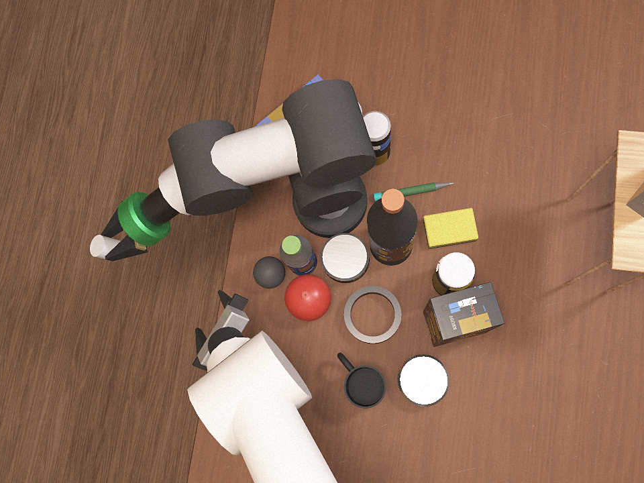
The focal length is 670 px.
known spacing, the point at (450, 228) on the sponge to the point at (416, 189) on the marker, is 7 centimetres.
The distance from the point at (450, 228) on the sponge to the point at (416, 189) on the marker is 7 centimetres.
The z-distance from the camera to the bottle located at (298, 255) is 80 centimetres.
